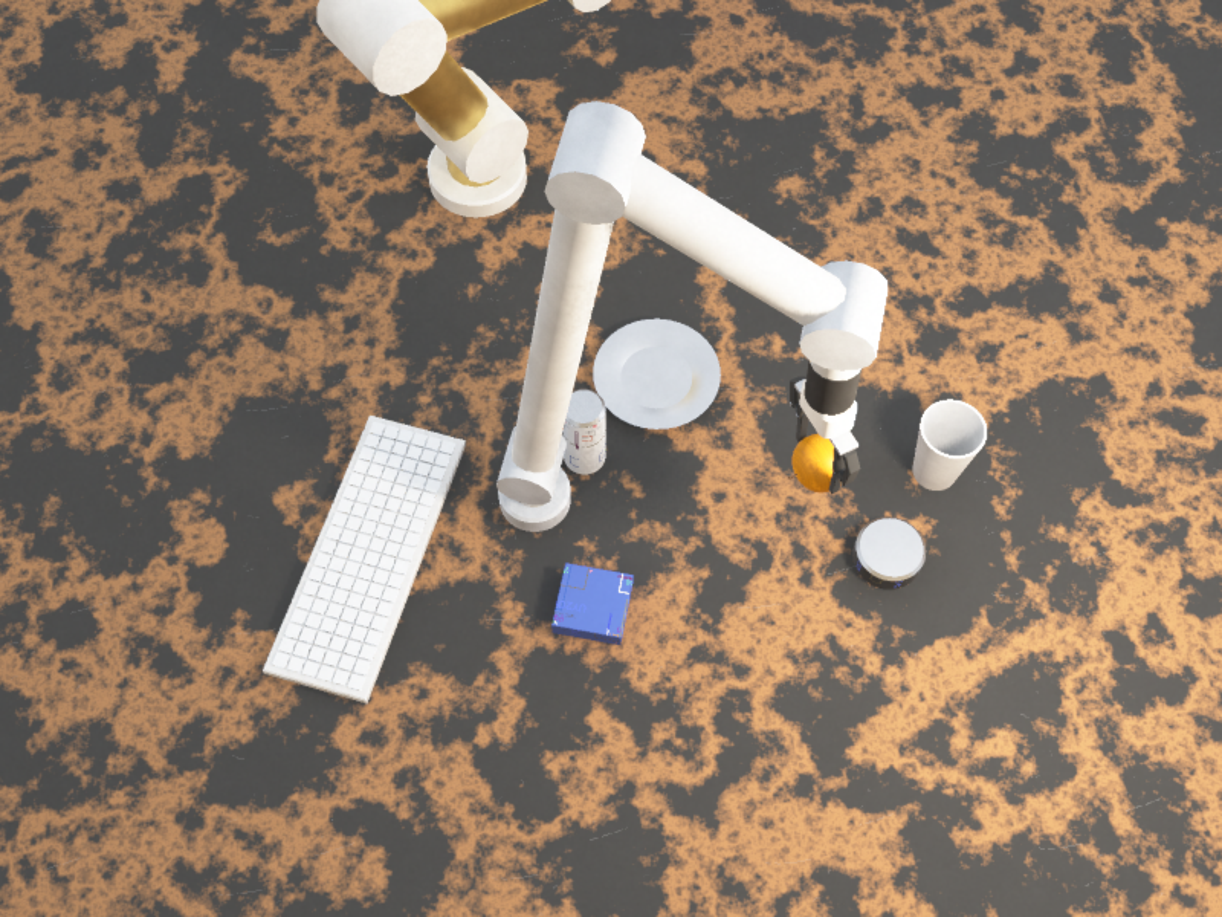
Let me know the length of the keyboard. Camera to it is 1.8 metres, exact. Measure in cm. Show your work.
Distance from the camera = 180.0 cm (from the question)
Edges: (315, 686), (414, 426)
Span in pixels = √((414 − 315)² + (686 − 426)²) = 278 px
Focal length ≈ 1450 px
True span = distance from the camera × span in pixels / focal length = 180.0 × 278 / 1450 = 34.5 cm
